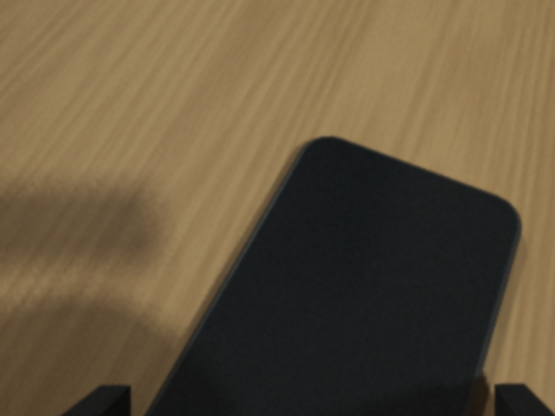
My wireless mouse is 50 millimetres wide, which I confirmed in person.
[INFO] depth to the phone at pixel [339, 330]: 149 millimetres
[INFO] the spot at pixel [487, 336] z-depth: 145 millimetres
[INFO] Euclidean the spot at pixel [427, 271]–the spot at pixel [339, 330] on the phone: 32 millimetres
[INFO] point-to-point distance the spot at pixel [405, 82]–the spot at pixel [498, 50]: 44 millimetres
